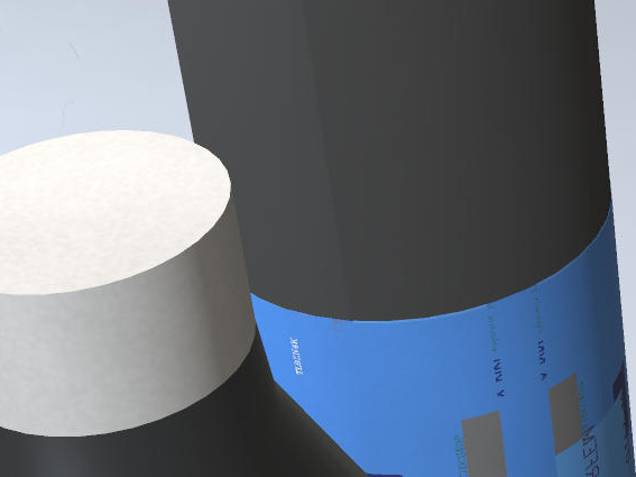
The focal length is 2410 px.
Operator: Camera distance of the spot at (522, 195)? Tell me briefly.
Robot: It's 48.3 centimeters away.
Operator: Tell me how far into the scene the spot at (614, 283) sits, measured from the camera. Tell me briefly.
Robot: It's 52.2 centimeters away.
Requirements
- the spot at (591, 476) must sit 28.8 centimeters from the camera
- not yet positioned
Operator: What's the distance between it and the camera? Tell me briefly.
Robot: Estimated at 52.9 centimeters.
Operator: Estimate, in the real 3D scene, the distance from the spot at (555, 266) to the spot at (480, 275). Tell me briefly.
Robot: Close to 1.9 centimeters.
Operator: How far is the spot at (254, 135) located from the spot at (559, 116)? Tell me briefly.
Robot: That's roughly 6.1 centimeters.
